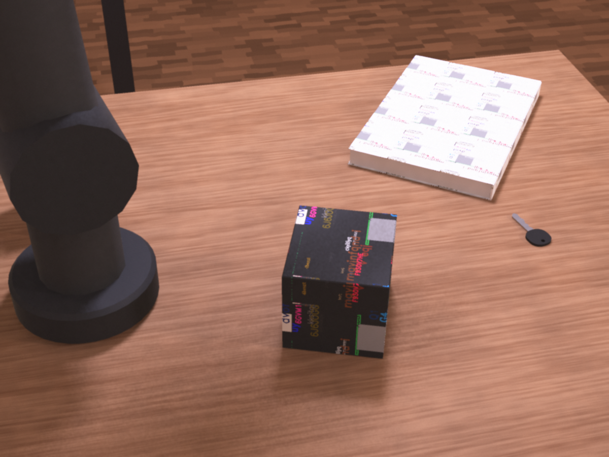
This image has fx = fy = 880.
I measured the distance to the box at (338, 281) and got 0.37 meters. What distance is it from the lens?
The depth is 0.37 meters.
